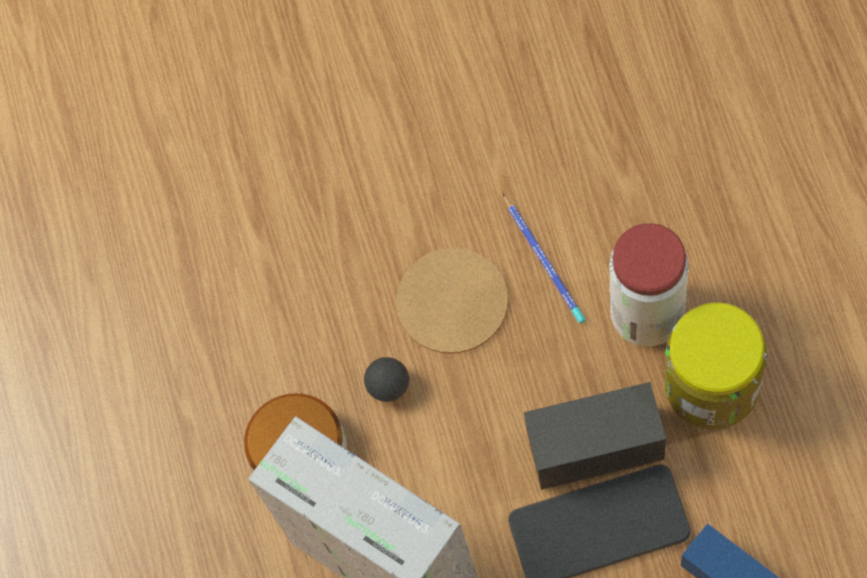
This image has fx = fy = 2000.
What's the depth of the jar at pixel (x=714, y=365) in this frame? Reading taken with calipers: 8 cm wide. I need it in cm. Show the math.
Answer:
Actual span ~ 8.0 cm, as given
Edges: (665, 362), (764, 368)
Apparent span = sqrt((764 - 665)**2 + (368 - 362)**2) = 99 px
Distance from the camera = focal length * actual span / apparent span = 2000 * 8.0 / 99 = 161.6 cm
